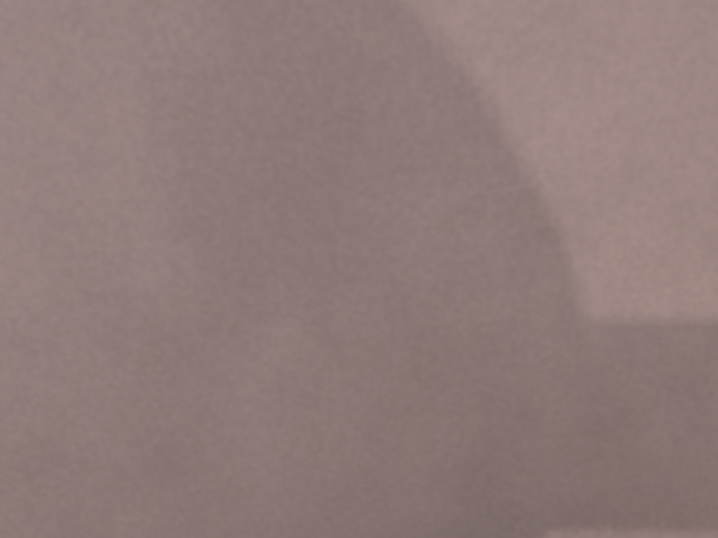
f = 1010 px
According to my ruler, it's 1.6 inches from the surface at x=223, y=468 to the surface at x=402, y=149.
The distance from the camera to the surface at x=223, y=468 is 4.3 inches.
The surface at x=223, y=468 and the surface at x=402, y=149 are 1.6 inches apart.
